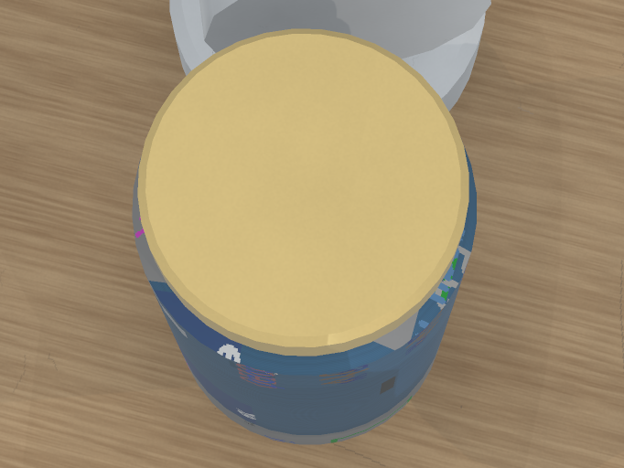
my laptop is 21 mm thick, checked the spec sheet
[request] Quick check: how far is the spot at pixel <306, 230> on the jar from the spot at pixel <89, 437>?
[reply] about 168 mm
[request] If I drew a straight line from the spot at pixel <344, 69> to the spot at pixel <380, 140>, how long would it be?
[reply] about 19 mm
